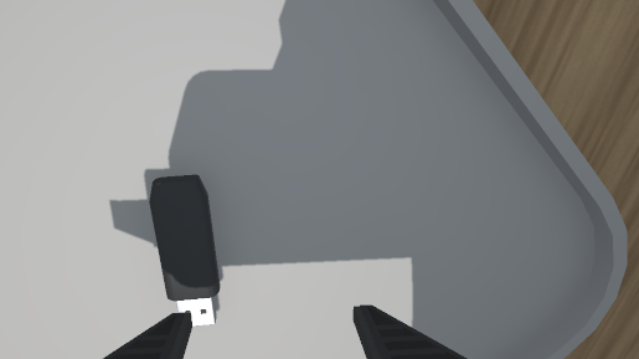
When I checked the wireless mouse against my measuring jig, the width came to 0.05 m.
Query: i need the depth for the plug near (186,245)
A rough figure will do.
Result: 0.12 m
